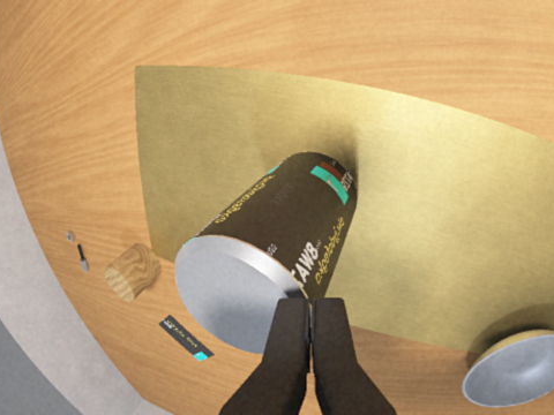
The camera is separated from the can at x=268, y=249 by 4.2 inches.
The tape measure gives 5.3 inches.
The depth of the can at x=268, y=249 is 5.3 inches.
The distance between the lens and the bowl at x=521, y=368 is 10.4 inches.
